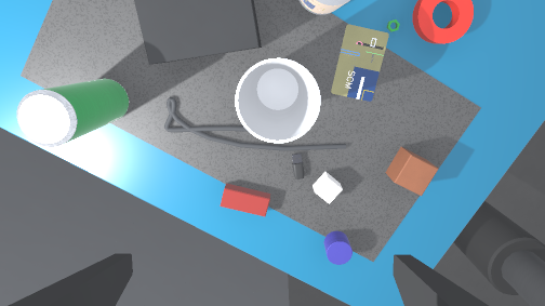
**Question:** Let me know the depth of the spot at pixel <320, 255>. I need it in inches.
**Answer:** 21.1 inches

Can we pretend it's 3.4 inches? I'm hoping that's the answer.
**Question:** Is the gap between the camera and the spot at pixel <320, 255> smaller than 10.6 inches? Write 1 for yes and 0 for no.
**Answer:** 0

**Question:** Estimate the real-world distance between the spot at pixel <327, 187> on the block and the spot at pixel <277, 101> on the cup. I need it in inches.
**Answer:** 5 inches

